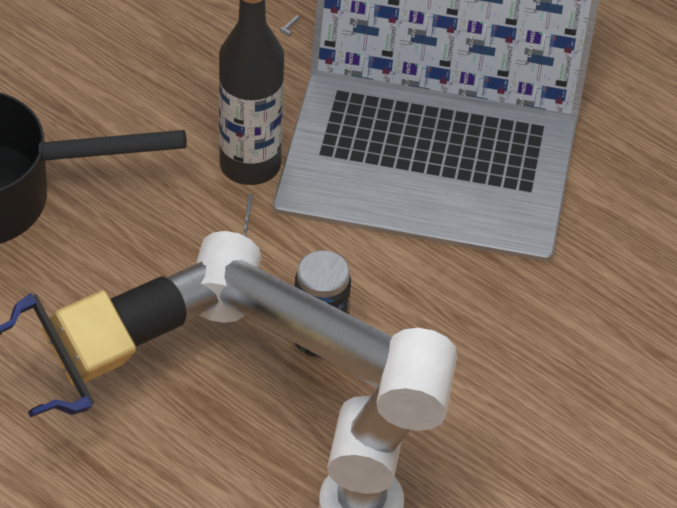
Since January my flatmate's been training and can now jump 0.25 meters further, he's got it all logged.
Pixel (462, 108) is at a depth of 2.71 meters.
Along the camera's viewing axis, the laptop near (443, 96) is 2.72 meters out.
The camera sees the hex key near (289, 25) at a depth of 2.8 meters.
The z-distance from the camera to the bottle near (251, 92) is 2.51 meters.
